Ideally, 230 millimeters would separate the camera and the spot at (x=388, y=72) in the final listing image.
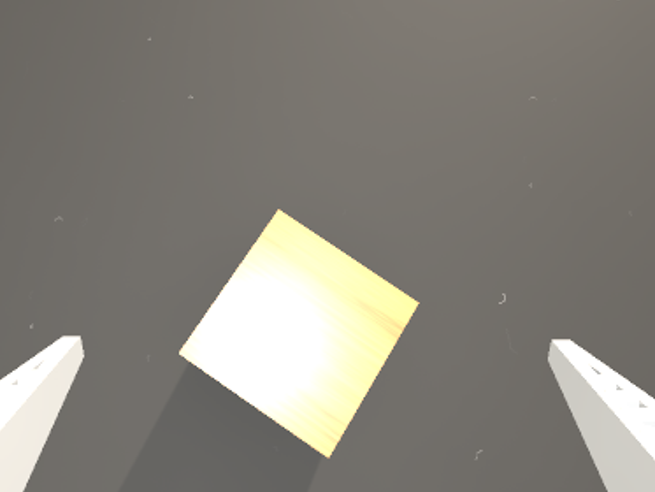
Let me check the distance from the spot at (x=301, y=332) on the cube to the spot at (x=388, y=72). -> about 151 millimeters
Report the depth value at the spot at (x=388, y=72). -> about 282 millimeters
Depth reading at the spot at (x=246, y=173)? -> about 264 millimeters
